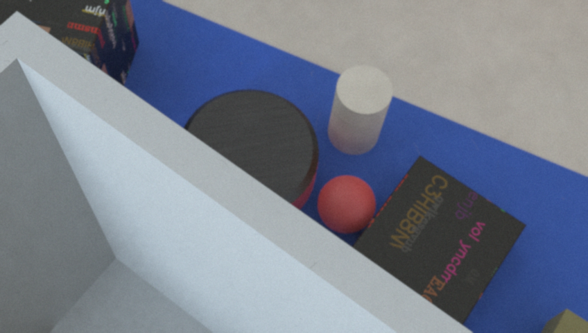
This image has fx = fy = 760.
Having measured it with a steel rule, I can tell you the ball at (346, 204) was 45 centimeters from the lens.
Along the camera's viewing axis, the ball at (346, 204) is 45 centimeters out.
